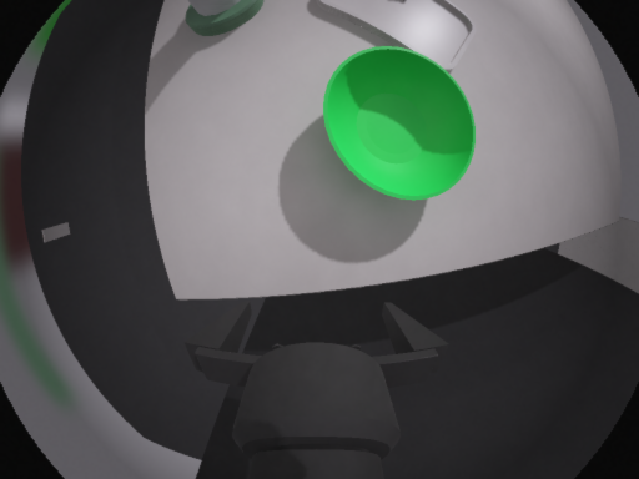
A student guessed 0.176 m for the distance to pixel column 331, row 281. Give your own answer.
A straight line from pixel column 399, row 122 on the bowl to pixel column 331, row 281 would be 0.162 m long.
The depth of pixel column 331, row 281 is 0.207 m.
